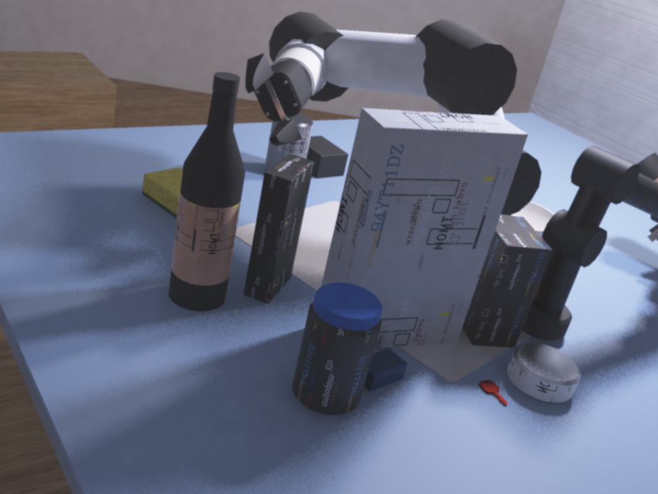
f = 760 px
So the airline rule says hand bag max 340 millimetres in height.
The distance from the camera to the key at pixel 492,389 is 948 millimetres.
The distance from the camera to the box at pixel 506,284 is 988 millimetres.
